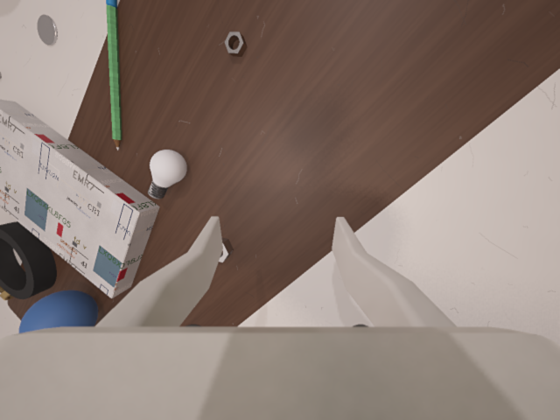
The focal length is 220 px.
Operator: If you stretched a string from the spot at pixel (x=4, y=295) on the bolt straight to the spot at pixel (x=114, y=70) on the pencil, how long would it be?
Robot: about 0.39 m
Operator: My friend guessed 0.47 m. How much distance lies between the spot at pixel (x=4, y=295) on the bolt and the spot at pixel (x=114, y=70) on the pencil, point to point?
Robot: about 0.39 m
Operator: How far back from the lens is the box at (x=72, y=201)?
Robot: about 0.22 m
